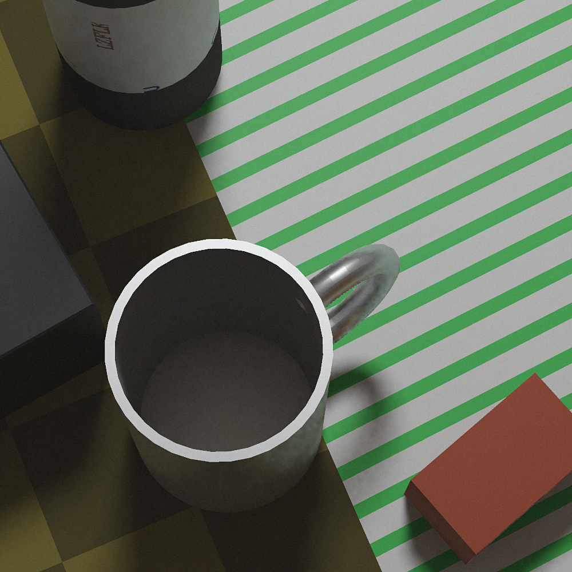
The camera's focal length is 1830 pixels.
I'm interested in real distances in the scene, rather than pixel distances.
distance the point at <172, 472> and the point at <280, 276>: ~0.074 metres.
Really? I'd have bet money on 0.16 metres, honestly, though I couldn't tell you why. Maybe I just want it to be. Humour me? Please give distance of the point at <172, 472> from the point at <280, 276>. ~0.074 metres.
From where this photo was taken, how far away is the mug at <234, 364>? ~0.657 metres.
